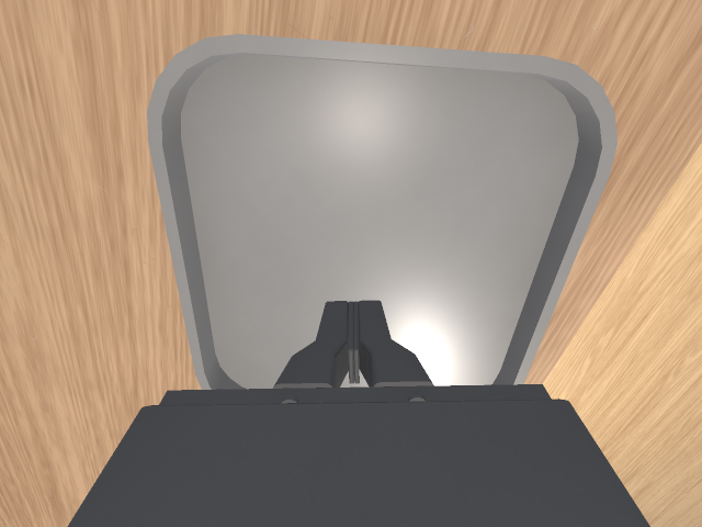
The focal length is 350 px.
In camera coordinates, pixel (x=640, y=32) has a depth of 164 mm.
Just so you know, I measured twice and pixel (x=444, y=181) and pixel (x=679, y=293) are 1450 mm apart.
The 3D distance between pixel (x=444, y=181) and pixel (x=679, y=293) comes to 1450 mm.
